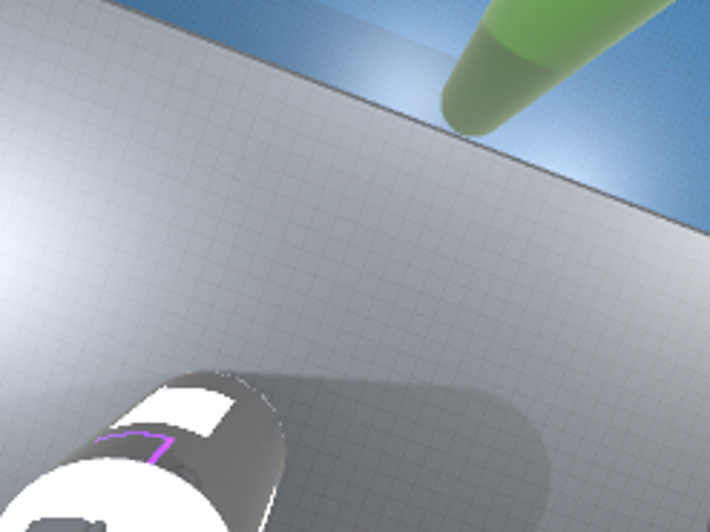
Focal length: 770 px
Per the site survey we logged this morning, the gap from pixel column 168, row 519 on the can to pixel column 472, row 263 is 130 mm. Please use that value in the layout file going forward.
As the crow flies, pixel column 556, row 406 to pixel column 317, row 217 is 101 mm.
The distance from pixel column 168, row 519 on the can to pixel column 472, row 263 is 130 mm.
